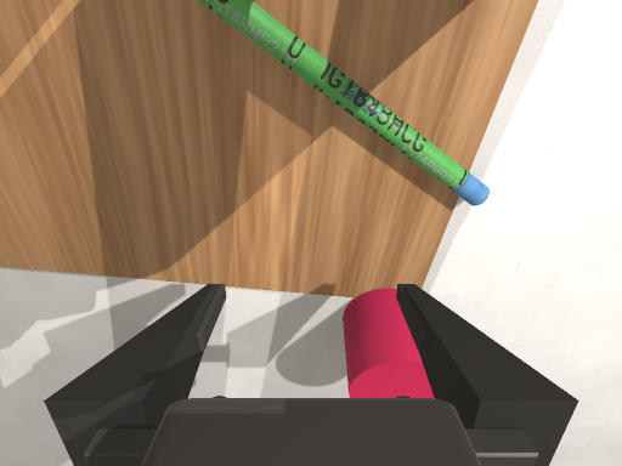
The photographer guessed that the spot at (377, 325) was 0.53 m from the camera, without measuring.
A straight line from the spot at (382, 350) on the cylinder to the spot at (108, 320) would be 0.156 m long.
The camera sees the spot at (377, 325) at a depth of 0.15 m.
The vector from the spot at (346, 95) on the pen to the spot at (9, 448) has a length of 0.406 m.
